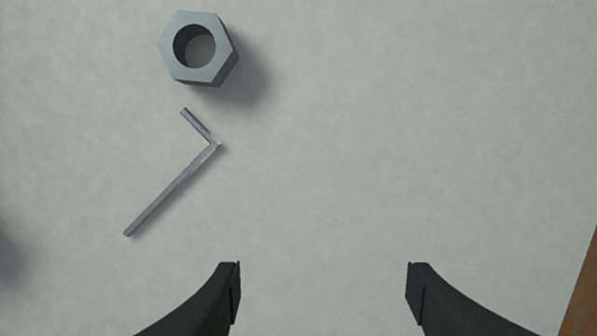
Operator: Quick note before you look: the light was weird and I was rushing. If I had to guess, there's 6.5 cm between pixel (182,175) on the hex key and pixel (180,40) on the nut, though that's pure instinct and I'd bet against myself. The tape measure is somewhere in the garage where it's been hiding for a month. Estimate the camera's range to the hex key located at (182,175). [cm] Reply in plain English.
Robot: Around 23 cm.
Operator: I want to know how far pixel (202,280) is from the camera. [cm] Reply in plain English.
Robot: Roughly 23.9 cm from the viewpoint.
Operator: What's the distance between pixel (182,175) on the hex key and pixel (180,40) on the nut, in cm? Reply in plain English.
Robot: ~8.1 cm
